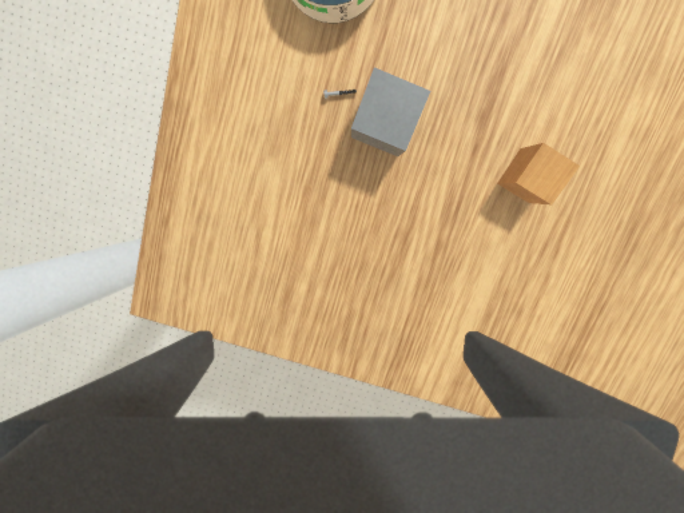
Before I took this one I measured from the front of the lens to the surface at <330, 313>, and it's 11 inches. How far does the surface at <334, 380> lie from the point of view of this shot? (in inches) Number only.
46

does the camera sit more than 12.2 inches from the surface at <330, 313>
no

